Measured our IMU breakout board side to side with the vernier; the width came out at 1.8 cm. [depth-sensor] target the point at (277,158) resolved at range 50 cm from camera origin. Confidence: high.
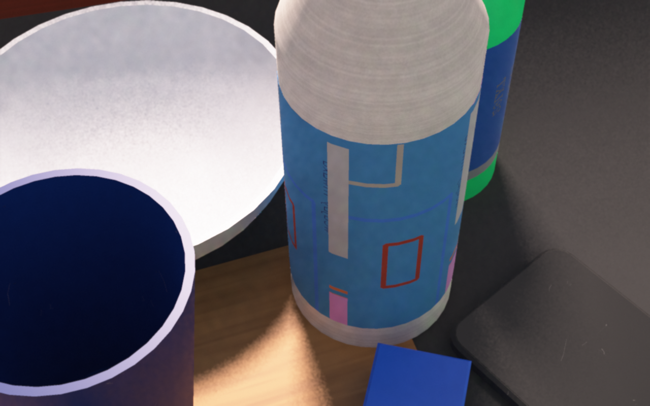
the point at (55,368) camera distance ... 44 cm
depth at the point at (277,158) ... 50 cm
